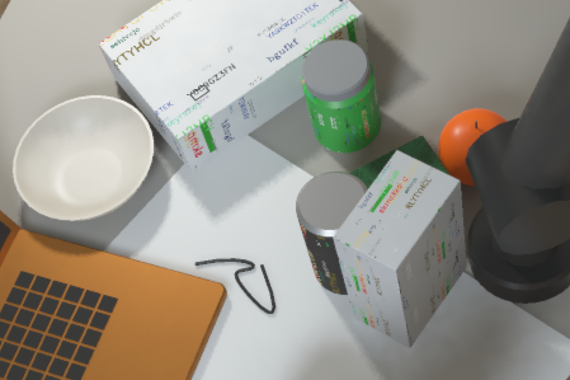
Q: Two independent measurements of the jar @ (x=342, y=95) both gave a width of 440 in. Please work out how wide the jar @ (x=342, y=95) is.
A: I think there's been a mix-up: it looks like 2.6 in, not 440 in.
